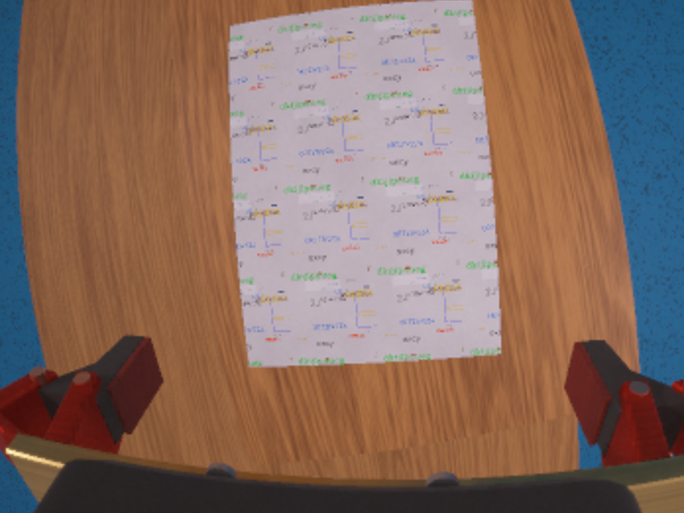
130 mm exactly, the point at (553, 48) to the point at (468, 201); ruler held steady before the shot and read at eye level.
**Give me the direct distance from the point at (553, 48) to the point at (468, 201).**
130 mm

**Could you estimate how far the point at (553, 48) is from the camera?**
294 mm

